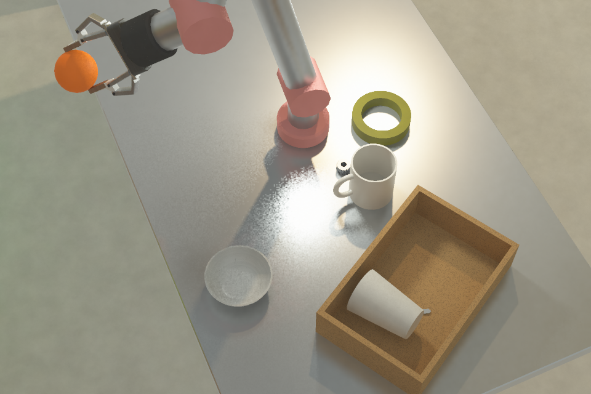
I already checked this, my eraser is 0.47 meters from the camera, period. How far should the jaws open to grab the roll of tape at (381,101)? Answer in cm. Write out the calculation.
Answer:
Distance ≈ 181.8 cm
Edge pixels: (352, 114), (410, 121)
Span in the image = √((410 − 352)² + (121 − 114)²) = 58 px
Focal length ≈ 970 px
Physical span = distance × span in the image ÷ focal length = 181.8 × 58 ÷ 970 = 10.9 cm
